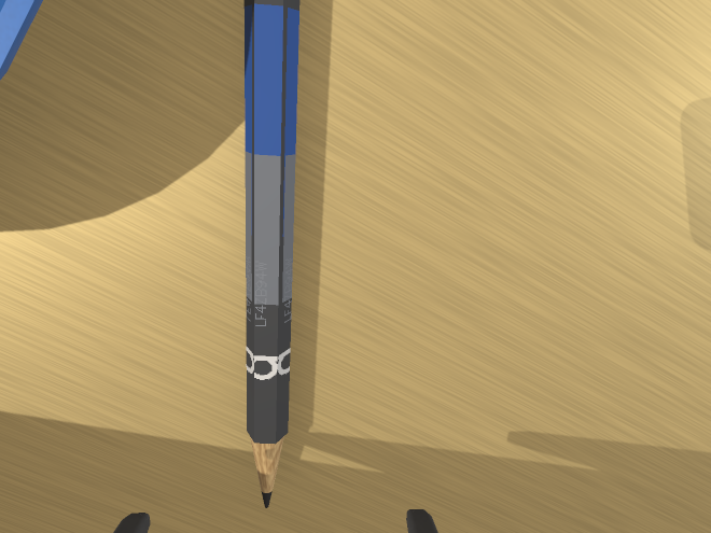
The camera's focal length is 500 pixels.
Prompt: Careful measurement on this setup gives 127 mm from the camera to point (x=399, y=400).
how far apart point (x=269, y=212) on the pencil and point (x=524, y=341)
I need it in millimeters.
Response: 69 mm

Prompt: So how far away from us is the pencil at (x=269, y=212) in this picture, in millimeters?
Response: 100 mm.

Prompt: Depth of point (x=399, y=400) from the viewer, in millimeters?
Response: It's 127 mm, as stated.

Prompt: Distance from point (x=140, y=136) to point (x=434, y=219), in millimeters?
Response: 65 mm

